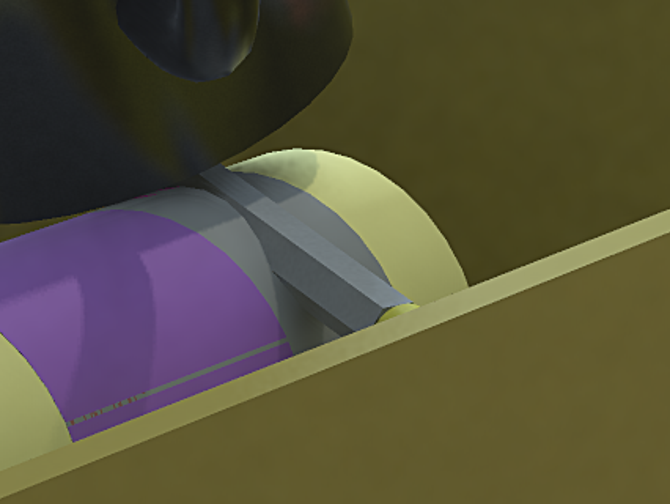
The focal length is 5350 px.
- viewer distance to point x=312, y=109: 76.6 centimetres
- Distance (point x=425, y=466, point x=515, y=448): 1.7 centimetres
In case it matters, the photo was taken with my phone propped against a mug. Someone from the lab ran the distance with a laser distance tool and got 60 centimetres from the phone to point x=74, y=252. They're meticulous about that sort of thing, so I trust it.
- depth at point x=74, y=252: 60 centimetres
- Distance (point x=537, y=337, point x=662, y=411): 2.8 centimetres
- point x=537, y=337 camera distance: 52.8 centimetres
